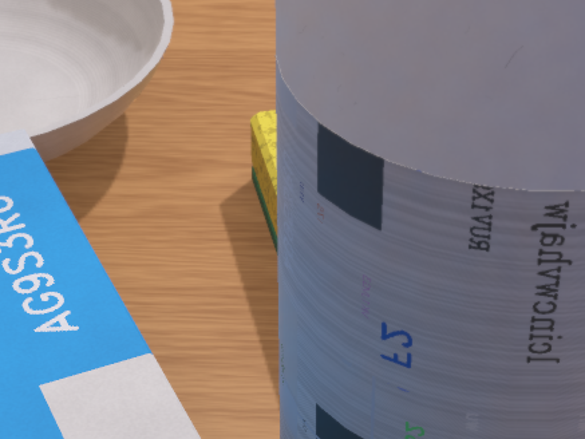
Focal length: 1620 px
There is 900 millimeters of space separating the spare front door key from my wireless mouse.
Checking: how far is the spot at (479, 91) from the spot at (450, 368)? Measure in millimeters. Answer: 56 millimeters.
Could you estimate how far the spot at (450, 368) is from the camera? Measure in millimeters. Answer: 275 millimeters.
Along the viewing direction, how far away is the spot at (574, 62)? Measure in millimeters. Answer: 236 millimeters.
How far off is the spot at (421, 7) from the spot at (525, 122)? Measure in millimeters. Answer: 24 millimeters.
